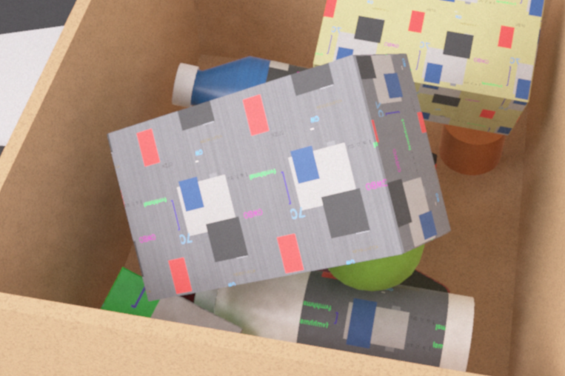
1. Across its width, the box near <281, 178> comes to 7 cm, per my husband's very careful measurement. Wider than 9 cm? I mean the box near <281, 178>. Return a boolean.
false
